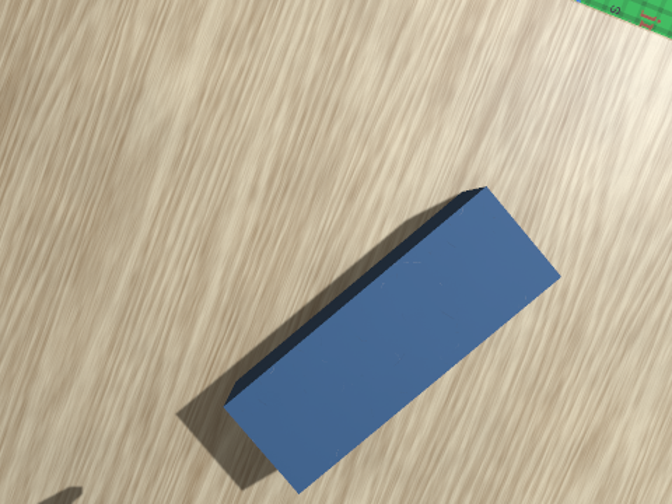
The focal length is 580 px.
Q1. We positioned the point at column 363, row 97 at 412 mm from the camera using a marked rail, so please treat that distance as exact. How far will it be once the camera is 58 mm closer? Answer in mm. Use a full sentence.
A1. It works out to 354 mm.

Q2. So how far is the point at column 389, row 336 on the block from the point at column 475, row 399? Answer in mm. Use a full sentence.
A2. The Euclidean distance from the point at column 389, row 336 on the block to the point at column 475, row 399 measures 108 mm.

